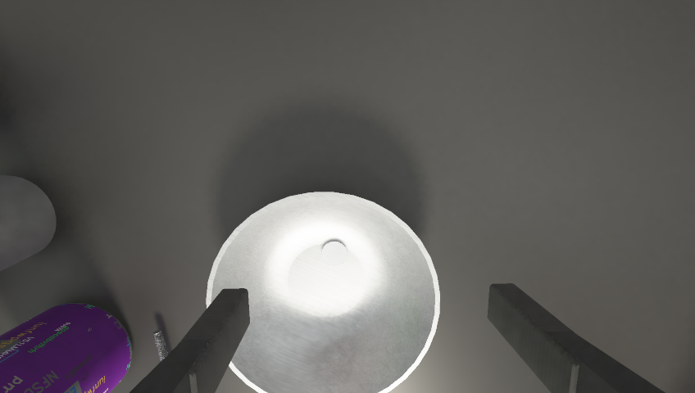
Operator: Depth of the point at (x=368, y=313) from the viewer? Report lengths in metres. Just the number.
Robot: 0.228
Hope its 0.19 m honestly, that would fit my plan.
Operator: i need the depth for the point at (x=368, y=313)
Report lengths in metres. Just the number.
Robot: 0.228
